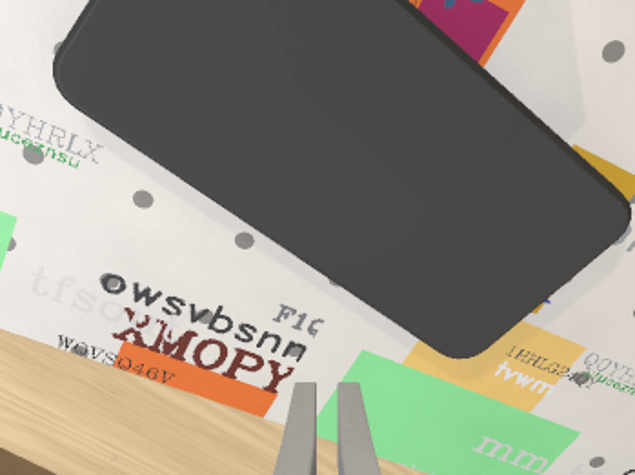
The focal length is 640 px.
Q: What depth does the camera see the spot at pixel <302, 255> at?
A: 17.5 centimeters.
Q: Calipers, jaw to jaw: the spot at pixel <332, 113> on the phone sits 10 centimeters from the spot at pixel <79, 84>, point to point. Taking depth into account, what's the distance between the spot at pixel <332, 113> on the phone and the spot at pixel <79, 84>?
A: 10 centimeters.
